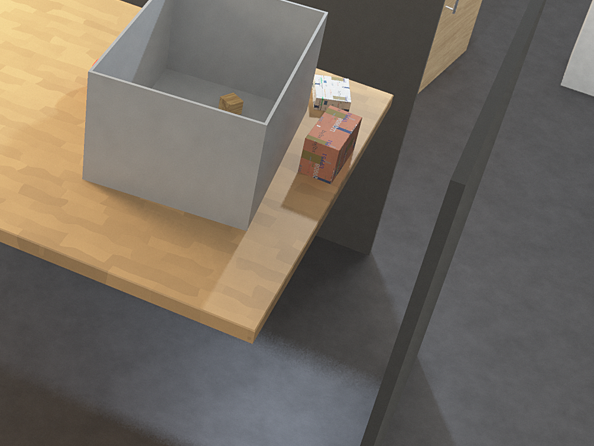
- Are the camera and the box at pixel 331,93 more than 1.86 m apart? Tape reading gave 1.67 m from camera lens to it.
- no
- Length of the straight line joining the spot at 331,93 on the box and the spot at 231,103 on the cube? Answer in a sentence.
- The distance from the spot at 331,93 on the box to the spot at 231,103 on the cube is 0.17 m.
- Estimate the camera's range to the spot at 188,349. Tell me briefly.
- The depth of the spot at 188,349 is 1.98 m.
